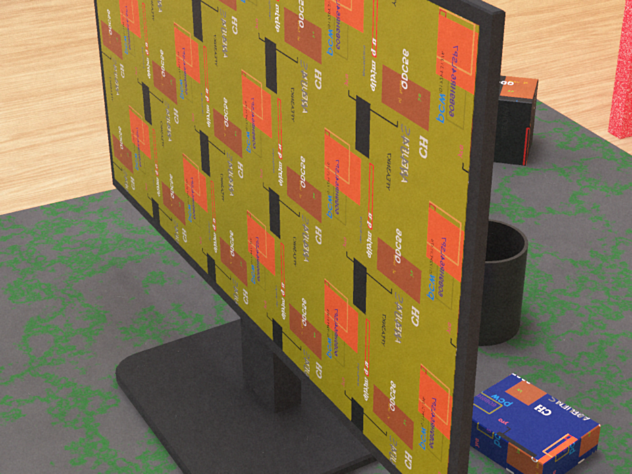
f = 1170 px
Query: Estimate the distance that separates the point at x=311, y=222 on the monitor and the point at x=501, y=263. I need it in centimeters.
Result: 28.1 cm
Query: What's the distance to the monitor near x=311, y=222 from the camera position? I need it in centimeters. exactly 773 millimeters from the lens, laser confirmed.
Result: 77.3 cm
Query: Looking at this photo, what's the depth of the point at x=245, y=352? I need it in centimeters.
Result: 96.6 cm
